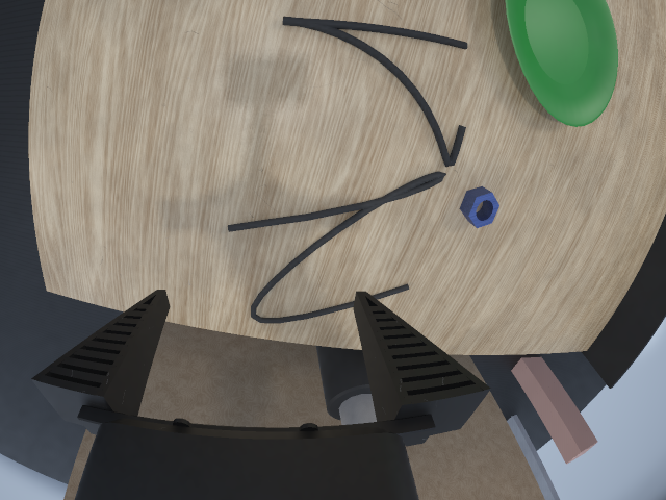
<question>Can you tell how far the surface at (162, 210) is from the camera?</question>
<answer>227 mm</answer>
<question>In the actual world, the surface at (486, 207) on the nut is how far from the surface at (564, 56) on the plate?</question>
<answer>188 mm</answer>
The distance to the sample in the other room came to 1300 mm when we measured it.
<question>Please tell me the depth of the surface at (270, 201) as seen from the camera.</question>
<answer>242 mm</answer>
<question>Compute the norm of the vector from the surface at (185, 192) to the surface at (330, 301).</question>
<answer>169 mm</answer>
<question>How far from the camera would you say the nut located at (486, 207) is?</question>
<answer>275 mm</answer>
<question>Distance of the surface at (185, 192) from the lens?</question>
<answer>224 mm</answer>
